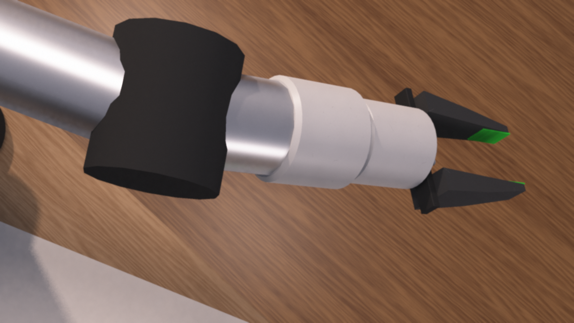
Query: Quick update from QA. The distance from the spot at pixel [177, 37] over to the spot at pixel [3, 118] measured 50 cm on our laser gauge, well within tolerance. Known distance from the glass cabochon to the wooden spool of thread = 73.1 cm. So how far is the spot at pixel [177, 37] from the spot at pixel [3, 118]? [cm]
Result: 50 centimetres
